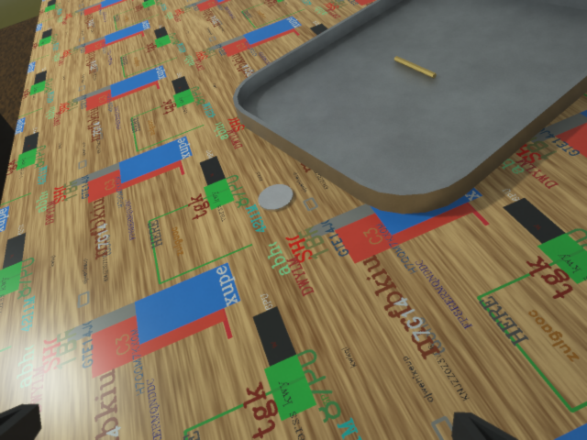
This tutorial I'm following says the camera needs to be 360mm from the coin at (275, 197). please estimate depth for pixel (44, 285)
Approx. 296mm
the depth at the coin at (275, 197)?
Approx. 302mm
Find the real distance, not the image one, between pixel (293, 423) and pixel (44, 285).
Approx. 195mm
